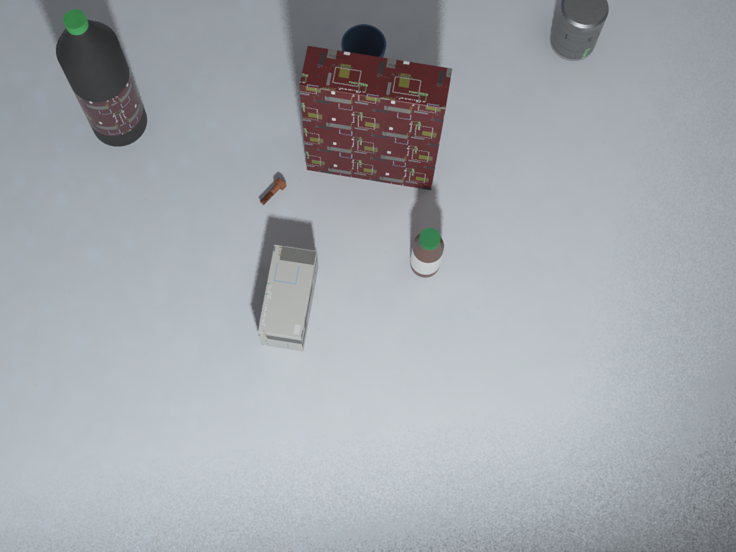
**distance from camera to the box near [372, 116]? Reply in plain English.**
The box near [372, 116] is at a depth of 1.57 m.

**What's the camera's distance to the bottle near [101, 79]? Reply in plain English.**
Measured from the camera, the bottle near [101, 79] is 1.59 m away.

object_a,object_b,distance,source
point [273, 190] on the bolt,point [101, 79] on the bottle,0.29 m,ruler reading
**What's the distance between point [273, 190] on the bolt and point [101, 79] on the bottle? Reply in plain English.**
A string stretched from point [273, 190] on the bolt to point [101, 79] on the bottle would measure 0.29 m.

